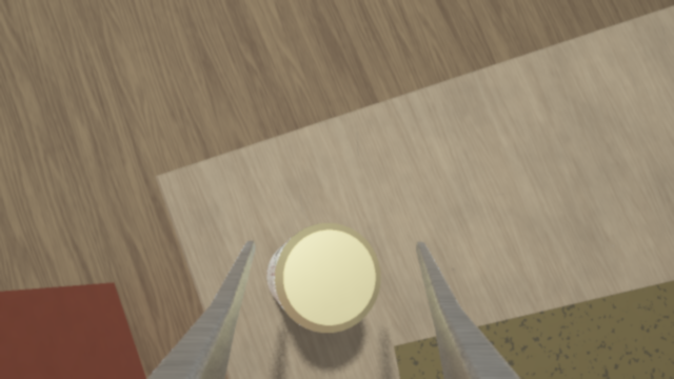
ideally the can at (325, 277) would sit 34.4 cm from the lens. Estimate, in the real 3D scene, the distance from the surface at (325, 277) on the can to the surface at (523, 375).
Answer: 24.6 cm
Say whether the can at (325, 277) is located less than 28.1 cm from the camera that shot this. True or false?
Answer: True
